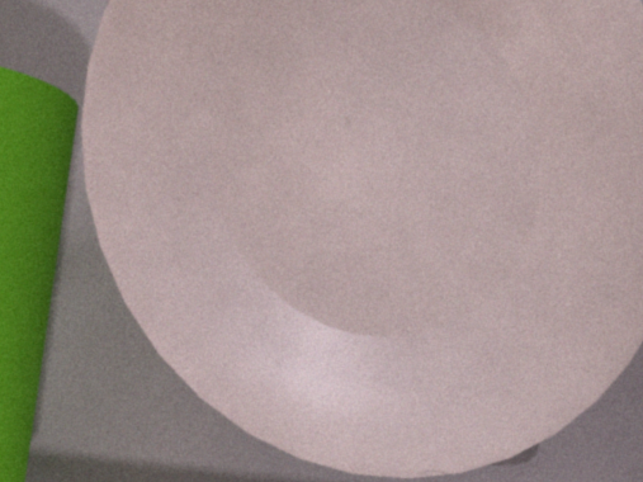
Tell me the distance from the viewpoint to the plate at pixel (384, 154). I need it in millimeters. Relative to the camera, the plate at pixel (384, 154) sits at a depth of 462 millimeters.
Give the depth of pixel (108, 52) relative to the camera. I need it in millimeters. Along the camera's viewing axis, pixel (108, 52) is 422 millimeters out.
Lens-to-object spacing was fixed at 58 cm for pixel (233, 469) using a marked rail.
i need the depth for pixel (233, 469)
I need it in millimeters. The camera sees pixel (233, 469) at a depth of 580 millimeters.
